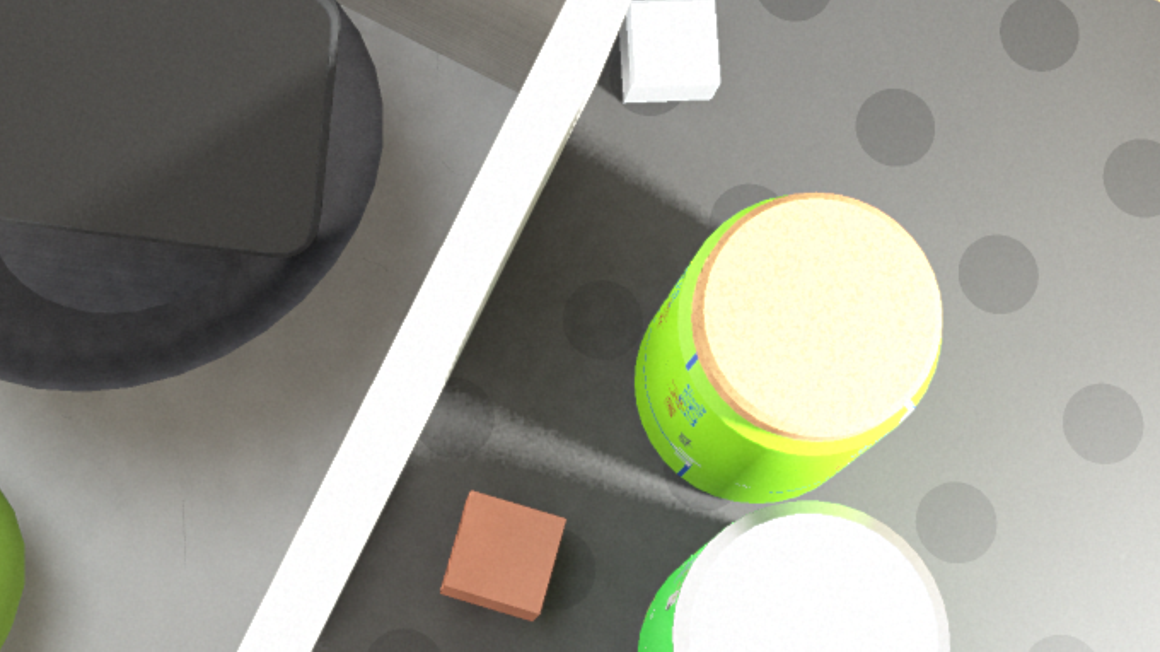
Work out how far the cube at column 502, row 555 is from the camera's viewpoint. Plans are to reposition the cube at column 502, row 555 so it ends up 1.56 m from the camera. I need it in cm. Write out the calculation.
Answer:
Actual span ~ 2.9 cm
Edge pixels: (454, 542), (551, 570)
Span in the image = sqrt((551 - 454)**2 + (570 - 542)**2) = 101 px
Focal length ~ 4190 px
Distance from the camera = focal length * actual span / span in the image = 4190 * 2.9 / 101 = 120.3 cm
